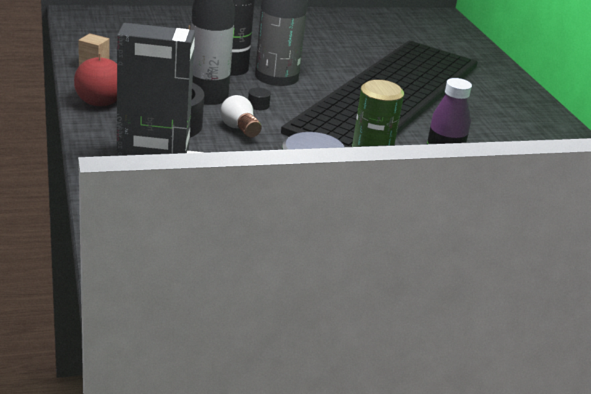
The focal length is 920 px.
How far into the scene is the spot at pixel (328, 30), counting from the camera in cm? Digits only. 165
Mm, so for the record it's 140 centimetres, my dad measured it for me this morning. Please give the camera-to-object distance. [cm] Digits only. 140
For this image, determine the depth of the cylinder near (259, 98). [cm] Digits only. 113.4
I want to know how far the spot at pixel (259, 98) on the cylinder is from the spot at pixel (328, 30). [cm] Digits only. 31.1
